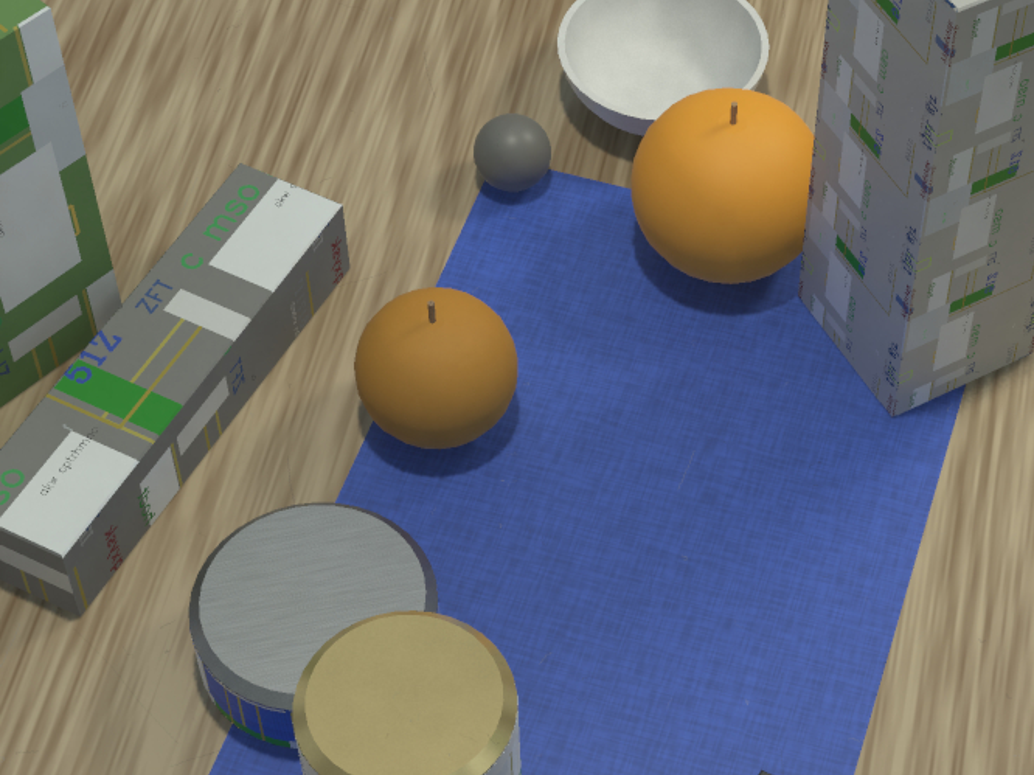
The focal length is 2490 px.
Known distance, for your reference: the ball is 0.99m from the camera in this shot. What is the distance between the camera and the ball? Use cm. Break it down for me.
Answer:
Depth: about 99.0 cm, as given
There's nothing to calculate: the depth is 99.0 cm.
